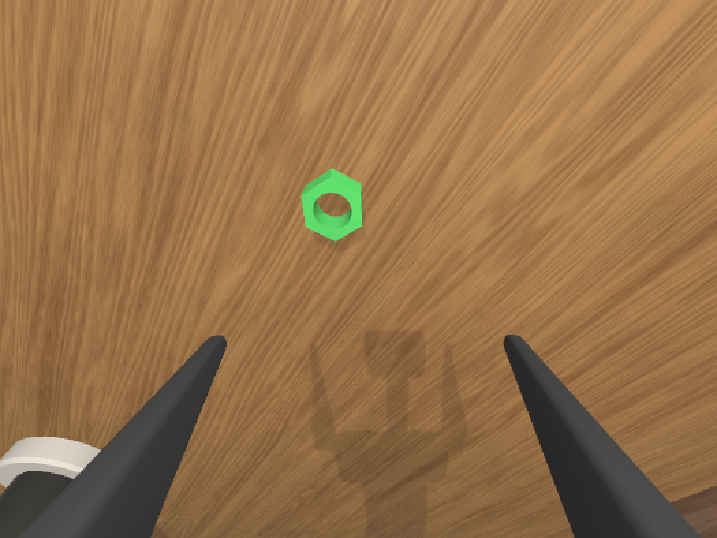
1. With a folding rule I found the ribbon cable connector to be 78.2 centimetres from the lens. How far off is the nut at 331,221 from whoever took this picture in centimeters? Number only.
15.9
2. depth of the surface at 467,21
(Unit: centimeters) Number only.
12.3
